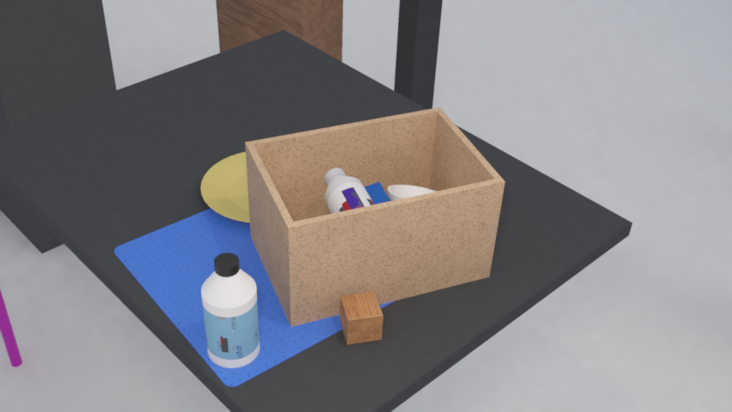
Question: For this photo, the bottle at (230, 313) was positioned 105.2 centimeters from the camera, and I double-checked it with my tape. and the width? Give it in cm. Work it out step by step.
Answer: Depth = 105.2 cm (from the question)
Edge pixels: (203, 311), (257, 308)
Apparent span = √((257 − 203)² + (311 − 308)²) = 54 px
Focal length ≈ 860 px
Real span = depth × apparent span ÷ focal length = 105.2 × 54 ÷ 860 = 6.6 cm
